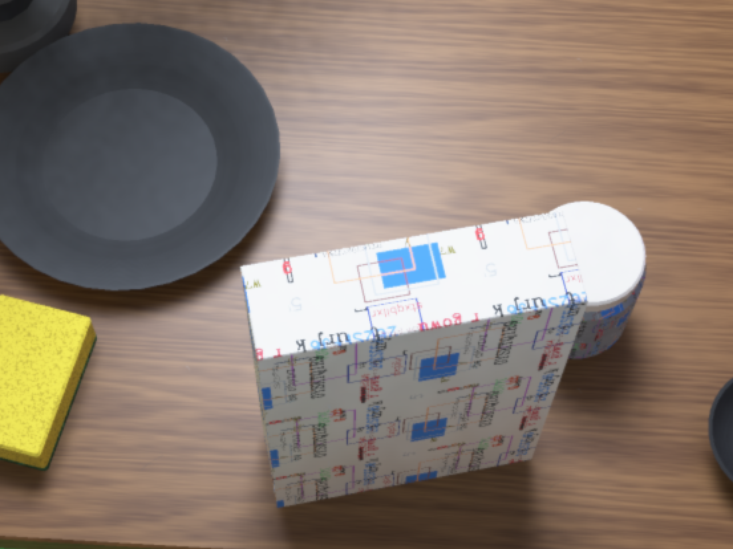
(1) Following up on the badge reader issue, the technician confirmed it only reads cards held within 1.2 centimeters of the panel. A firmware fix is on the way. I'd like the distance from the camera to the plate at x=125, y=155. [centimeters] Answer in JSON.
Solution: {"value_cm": 121.1}
